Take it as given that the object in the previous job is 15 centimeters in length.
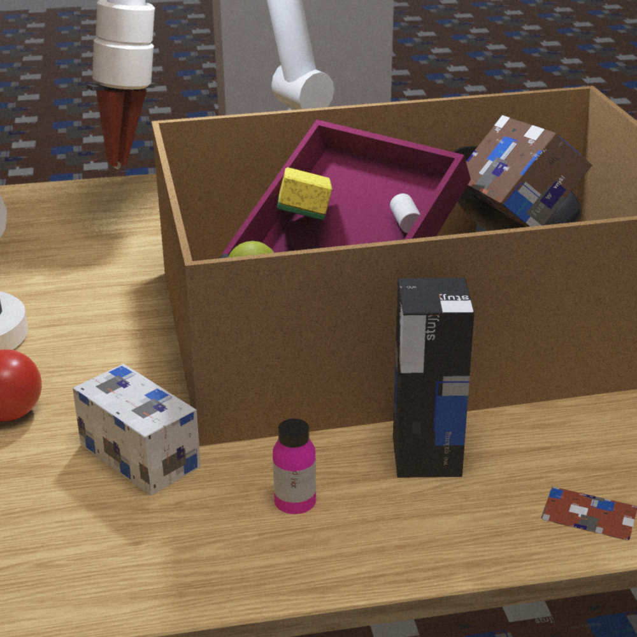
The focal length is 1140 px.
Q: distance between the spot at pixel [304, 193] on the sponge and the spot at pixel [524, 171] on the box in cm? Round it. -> Close to 25 centimeters.
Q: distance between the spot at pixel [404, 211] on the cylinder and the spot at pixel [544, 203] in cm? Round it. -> 16 centimeters or so.
